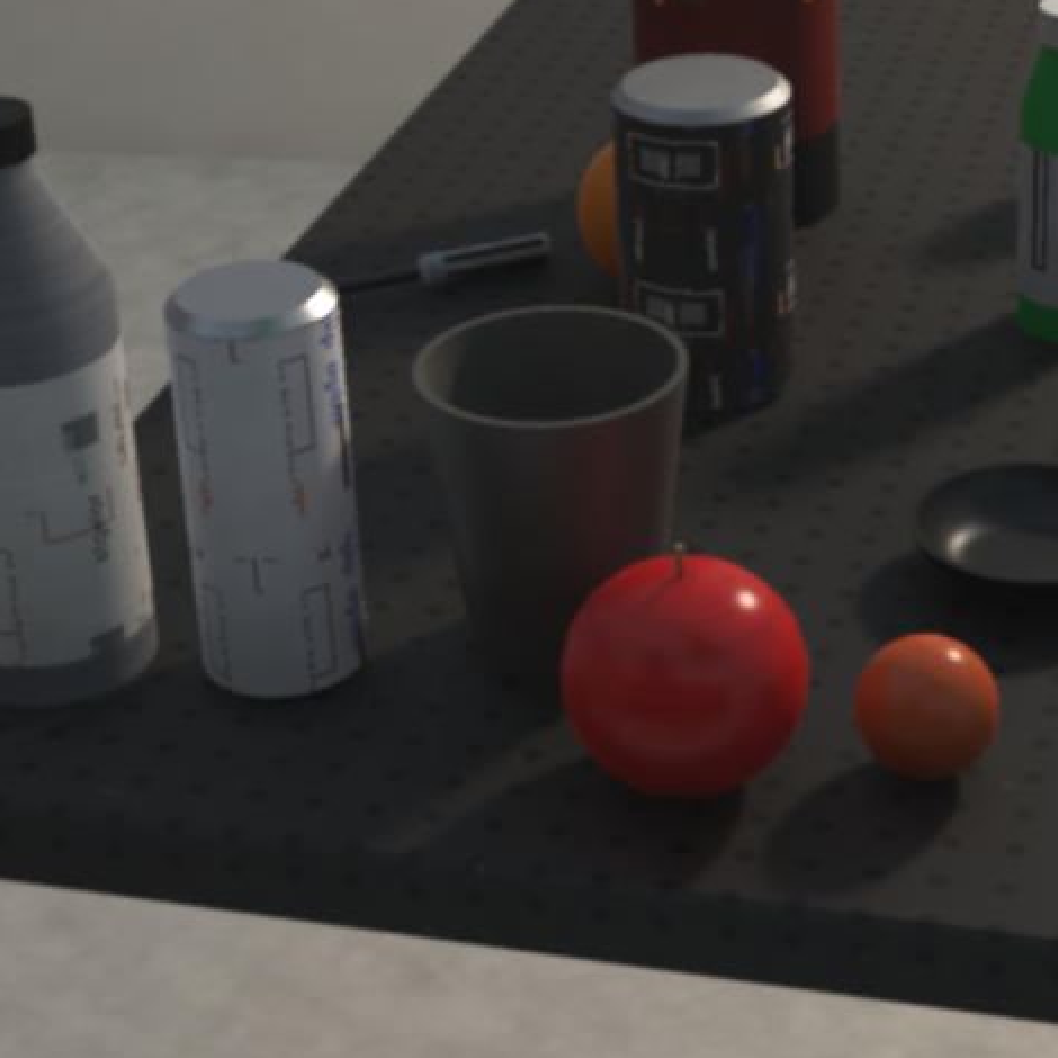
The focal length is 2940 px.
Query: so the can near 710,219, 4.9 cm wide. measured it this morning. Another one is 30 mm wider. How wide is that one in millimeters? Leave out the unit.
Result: 79
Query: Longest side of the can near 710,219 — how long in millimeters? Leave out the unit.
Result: 102
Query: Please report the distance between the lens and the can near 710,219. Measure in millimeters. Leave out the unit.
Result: 820
